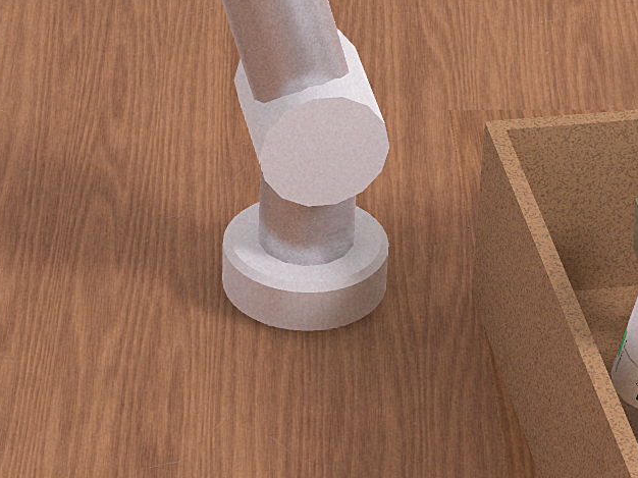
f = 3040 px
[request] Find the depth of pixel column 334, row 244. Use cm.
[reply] roughly 171 centimetres
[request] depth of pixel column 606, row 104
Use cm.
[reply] roughly 193 centimetres
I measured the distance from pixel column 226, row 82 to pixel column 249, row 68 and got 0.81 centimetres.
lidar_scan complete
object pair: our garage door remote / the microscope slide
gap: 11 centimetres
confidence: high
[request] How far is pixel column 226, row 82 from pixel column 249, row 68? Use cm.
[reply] Roughly 28 centimetres. The 0.81 centimetres figure must have the wrong number or unit.
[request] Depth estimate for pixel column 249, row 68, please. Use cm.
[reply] roughly 165 centimetres
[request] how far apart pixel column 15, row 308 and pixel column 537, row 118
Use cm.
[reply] roughly 32 centimetres
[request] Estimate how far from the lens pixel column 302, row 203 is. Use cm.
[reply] roughly 168 centimetres
